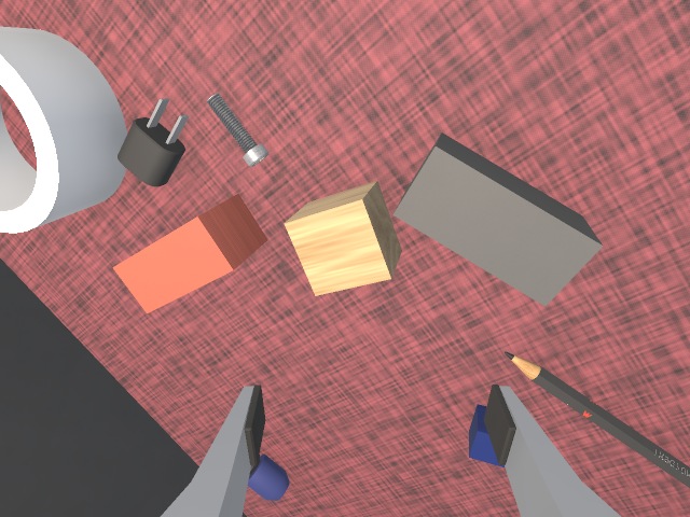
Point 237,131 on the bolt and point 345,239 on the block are 79 millimeters apart.
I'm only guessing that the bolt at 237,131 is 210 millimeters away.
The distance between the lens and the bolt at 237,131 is 217 millimeters.
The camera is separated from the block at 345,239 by 199 millimeters.
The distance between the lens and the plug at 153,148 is 223 millimeters.
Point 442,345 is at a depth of 247 millimeters.
